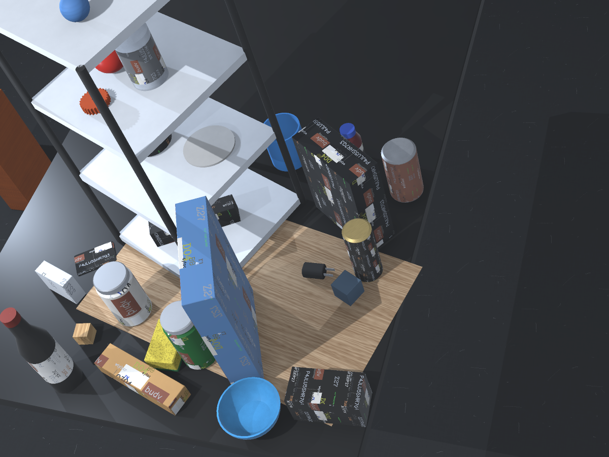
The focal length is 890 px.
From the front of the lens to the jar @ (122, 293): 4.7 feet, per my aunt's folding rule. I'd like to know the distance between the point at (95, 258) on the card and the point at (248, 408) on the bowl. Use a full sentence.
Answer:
Measured in 3D, the distance from the point at (95, 258) on the card to the point at (248, 408) on the bowl is 1.5 feet.
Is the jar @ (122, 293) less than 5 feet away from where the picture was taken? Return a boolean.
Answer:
true
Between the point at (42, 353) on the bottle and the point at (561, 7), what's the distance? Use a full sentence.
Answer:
A string stretched from the point at (42, 353) on the bottle to the point at (561, 7) would measure 6.9 feet.
